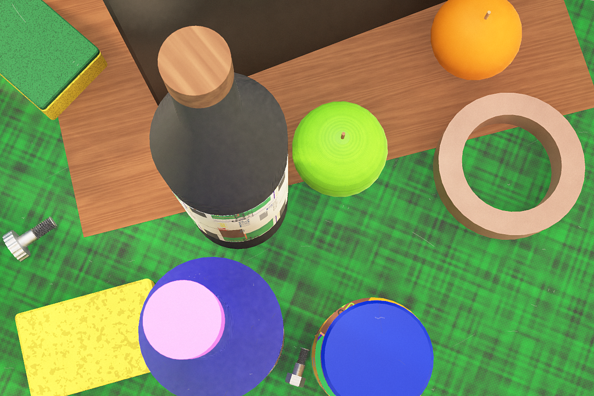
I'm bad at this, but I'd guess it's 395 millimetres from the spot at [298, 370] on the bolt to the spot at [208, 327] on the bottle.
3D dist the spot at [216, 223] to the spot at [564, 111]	312 millimetres
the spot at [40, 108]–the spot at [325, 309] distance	263 millimetres
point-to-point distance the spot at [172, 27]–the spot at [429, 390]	321 millimetres
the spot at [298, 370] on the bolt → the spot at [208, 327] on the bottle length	294 millimetres
